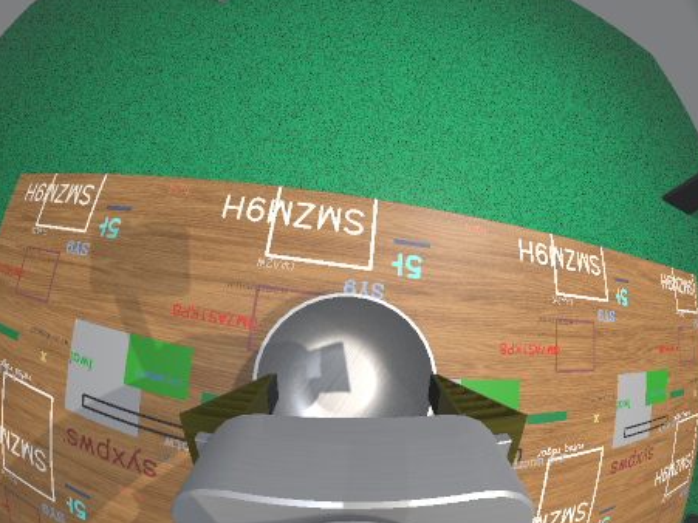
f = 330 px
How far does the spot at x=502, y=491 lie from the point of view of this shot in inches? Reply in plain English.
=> The spot at x=502, y=491 has a depth from the camera of 2.4in.
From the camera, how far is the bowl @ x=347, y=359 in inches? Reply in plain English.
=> Measured from the camera, the bowl @ x=347, y=359 is 11.3in away.
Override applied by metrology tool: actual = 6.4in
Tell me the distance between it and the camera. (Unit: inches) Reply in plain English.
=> The camera is separated from the bowl @ x=347, y=359 by 6.4in.
